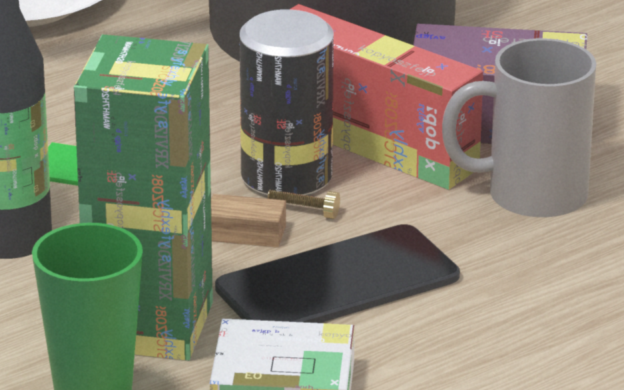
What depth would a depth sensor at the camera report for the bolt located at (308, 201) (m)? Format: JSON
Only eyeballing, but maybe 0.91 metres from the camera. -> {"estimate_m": 2.06}
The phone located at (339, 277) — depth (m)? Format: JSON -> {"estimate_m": 1.98}
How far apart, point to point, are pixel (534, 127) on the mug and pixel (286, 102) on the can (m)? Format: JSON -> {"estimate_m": 0.17}
